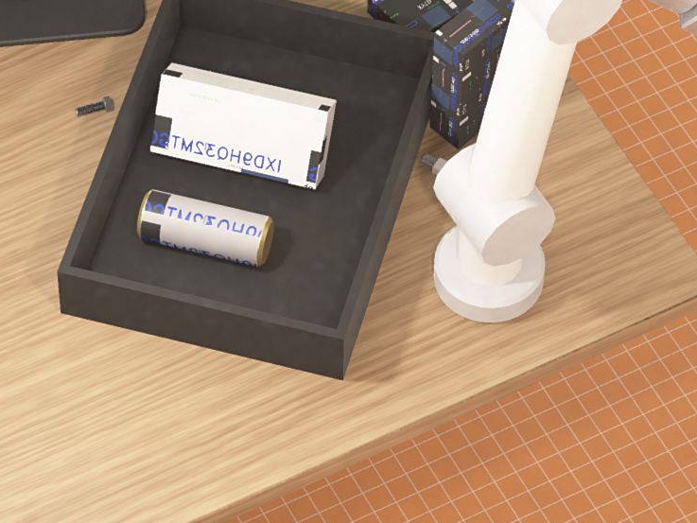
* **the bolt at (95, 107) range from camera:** 4.07m
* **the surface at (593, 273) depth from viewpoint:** 3.97m
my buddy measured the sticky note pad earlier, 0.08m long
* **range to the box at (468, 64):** 3.95m
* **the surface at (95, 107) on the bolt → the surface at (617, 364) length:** 1.03m
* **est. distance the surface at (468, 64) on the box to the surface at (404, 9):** 0.2m
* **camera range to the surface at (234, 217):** 3.94m
